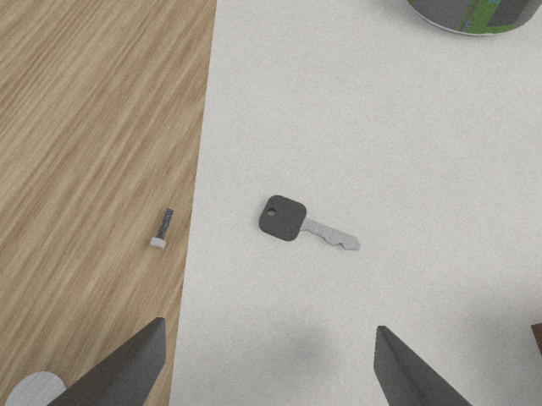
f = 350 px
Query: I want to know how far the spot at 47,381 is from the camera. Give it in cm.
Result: 13.7 centimetres
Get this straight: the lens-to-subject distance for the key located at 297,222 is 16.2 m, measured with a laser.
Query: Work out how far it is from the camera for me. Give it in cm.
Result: 16.2 m can't be right. It looks like about 16.2 centimetres.
